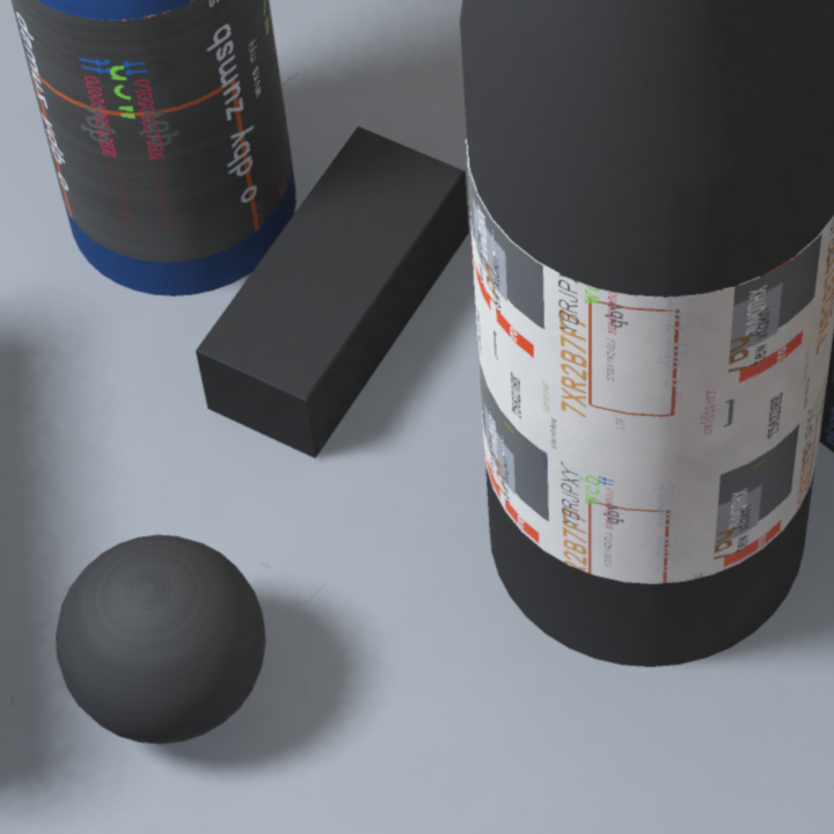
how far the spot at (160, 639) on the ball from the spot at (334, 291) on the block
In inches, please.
About 4.4 inches.
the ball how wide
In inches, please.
About 1.8 inches.
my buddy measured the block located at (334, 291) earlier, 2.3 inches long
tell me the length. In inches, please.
2.3 inches.
